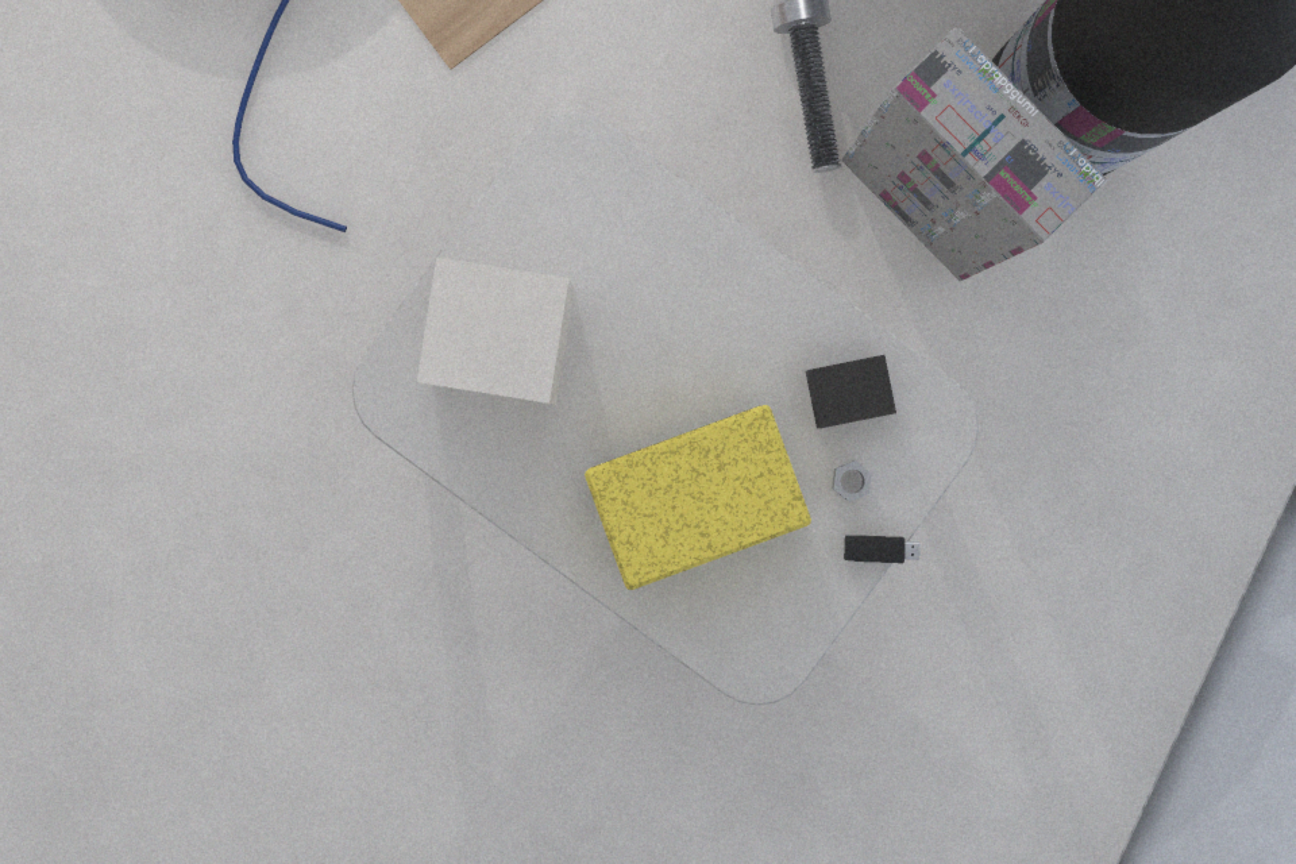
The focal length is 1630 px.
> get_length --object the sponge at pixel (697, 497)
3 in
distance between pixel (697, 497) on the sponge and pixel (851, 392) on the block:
3 in.
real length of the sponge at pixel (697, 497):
3 in.
